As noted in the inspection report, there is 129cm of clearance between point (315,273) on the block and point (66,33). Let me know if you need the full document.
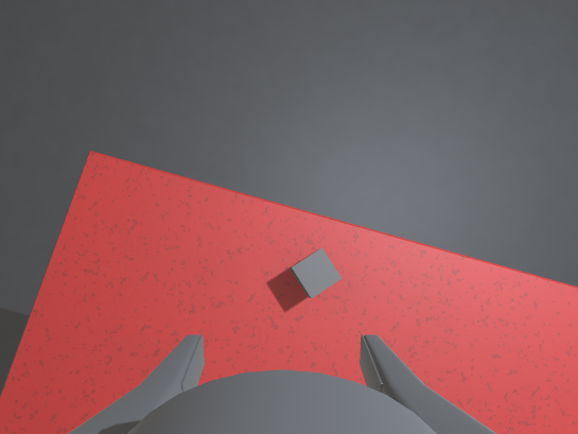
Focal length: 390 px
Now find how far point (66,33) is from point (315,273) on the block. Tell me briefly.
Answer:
Straight line: 129cm.
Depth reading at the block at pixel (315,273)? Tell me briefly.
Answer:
38.6cm from the camera.
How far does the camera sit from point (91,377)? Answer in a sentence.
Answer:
That's 39.1cm.
